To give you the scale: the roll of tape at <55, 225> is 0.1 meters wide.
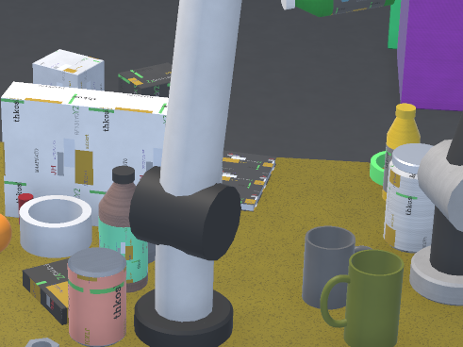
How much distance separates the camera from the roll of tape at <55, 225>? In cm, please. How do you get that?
Actual size = 10.0 cm (as stated)
Opposite edges: (20, 226), (90, 226)
Apparent size = 90 - 20 = 70 px
Focal length ≈ 1640 px
Depth = focal length × actual size / apparent size = 1640 × 10.0 / 70 = 234.3 cm
